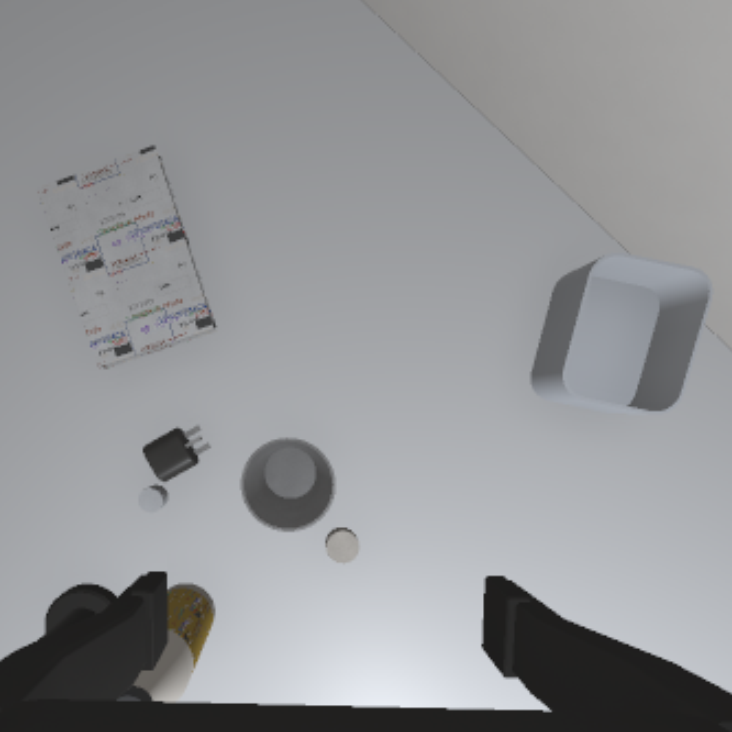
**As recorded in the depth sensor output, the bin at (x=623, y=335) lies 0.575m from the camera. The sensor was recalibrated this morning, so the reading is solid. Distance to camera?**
Based on your figure, 0.575m.

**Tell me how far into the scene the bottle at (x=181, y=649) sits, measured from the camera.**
Depth: 0.367m.

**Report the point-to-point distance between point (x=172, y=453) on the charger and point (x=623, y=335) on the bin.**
I get 0.488m.

